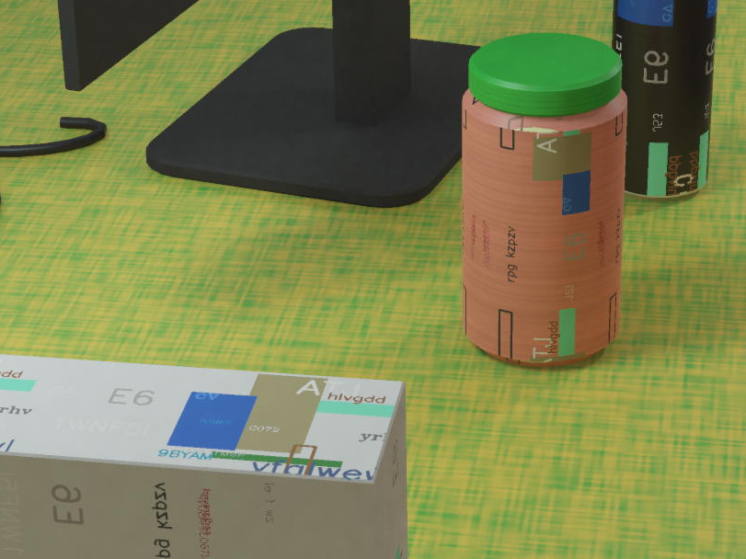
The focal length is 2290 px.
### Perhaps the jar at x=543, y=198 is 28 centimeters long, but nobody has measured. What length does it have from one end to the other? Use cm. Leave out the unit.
15.4

